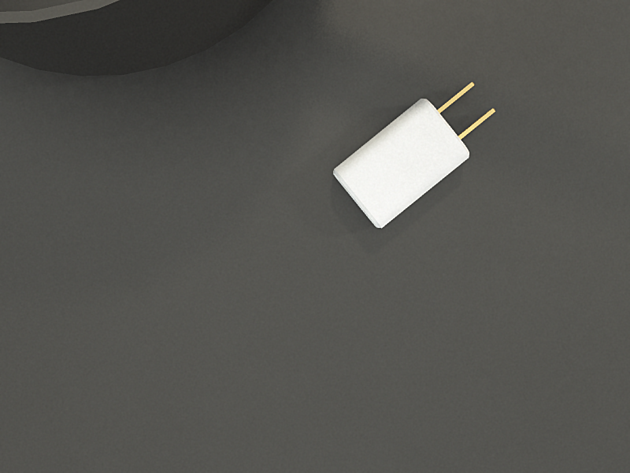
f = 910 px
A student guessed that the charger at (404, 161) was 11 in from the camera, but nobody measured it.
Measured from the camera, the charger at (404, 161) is 13 in away.
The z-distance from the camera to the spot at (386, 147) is 13 in.
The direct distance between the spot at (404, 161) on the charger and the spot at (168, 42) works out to 4 in.
